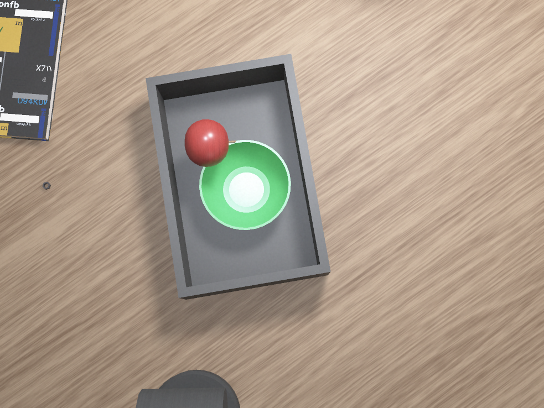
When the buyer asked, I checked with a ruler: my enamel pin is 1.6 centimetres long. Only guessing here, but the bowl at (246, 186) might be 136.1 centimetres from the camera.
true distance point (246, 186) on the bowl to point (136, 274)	19.8 centimetres
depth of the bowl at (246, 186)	109.2 centimetres
